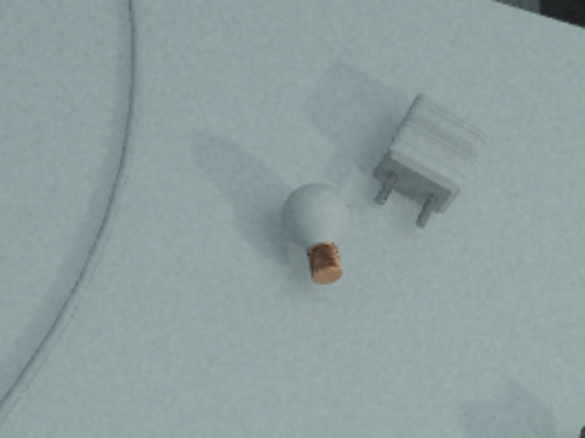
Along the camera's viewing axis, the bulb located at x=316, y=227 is 338 millimetres out.
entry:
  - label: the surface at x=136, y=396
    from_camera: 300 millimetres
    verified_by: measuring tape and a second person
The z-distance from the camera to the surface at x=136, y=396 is 300 millimetres.
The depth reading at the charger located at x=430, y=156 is 380 millimetres.
